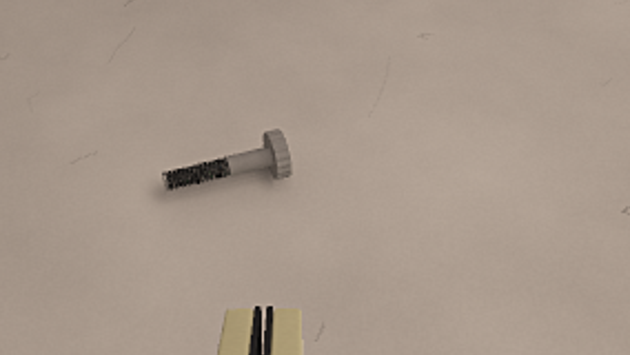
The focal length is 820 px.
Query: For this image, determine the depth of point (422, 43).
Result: 242 millimeters
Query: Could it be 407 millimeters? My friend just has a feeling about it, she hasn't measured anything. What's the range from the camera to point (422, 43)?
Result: 242 millimeters
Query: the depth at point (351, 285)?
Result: 182 millimeters
